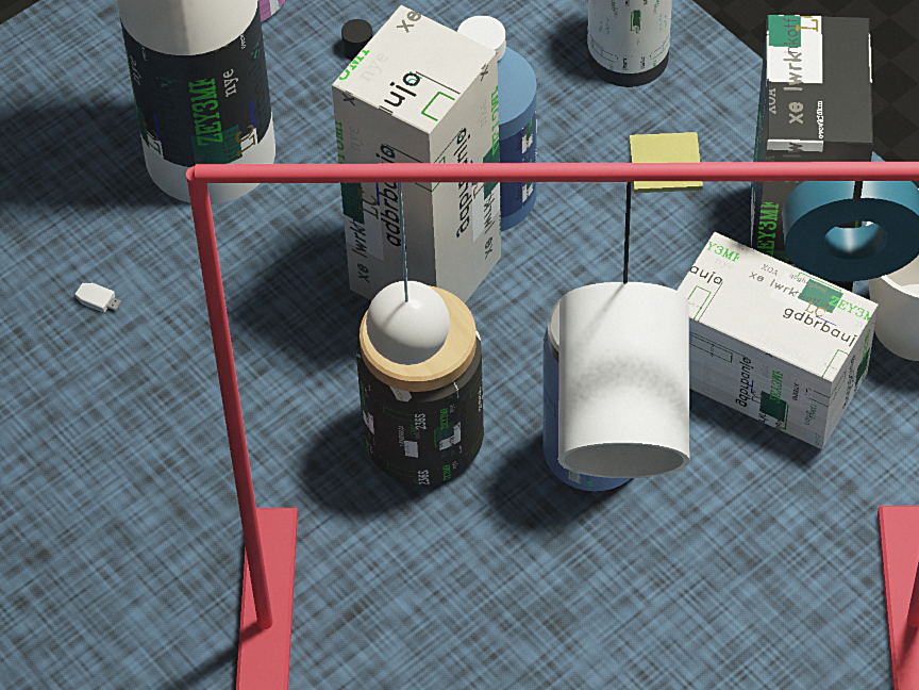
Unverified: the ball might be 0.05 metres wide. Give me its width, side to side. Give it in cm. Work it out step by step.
Distance from the camera ≈ 147.8 cm
Edges: (378, 352), (436, 294)
Apparent size = √((436 − 378)² + (352 − 294)²) = 82 px
Focal length ≈ 2910 px
Physical size = distance from the camera × apparent size ÷ focal length = 147.8 × 82 ÷ 2910 = 4.2 cm
